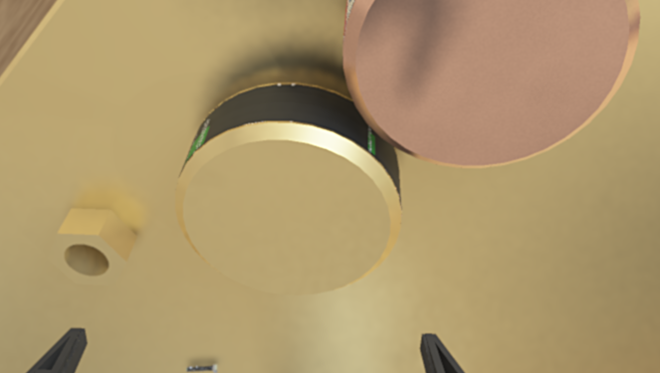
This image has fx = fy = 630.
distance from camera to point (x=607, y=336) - 12.4 inches
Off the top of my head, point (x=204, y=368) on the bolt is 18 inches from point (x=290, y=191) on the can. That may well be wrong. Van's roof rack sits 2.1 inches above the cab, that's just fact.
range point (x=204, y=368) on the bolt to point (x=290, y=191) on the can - 6.6 inches
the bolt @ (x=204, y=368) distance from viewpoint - 13.7 inches
